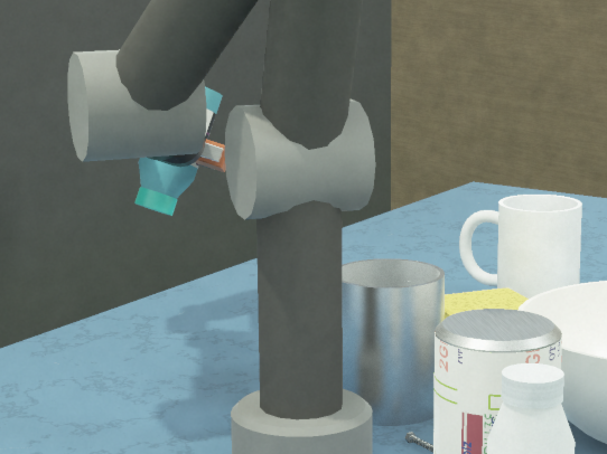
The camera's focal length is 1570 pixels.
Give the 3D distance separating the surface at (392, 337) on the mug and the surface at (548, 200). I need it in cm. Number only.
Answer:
31.9
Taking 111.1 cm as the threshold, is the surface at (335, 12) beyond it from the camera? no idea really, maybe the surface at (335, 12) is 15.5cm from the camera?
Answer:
no
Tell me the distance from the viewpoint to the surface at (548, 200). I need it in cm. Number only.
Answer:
126.9
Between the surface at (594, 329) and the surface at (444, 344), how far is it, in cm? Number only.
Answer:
28.6
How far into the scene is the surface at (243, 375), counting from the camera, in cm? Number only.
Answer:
111.6
